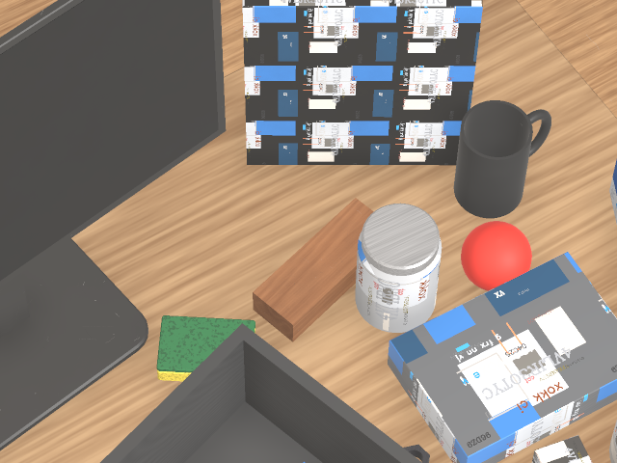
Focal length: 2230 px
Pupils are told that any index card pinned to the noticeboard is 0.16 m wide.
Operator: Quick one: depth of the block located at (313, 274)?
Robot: 2.08 m, roughly.
